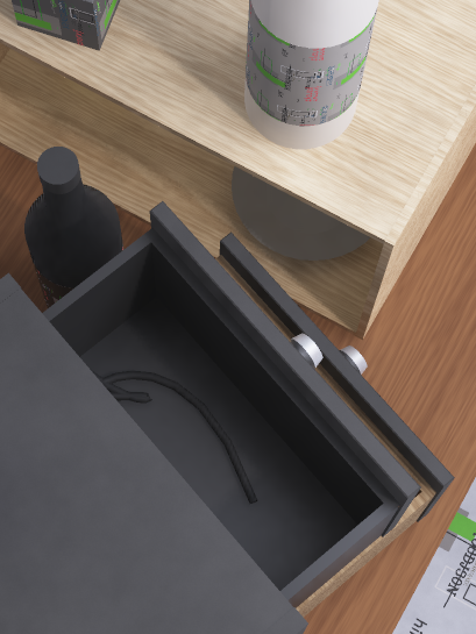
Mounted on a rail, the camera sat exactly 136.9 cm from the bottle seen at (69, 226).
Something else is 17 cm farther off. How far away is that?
153.9 cm
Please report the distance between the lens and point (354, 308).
164.3 cm
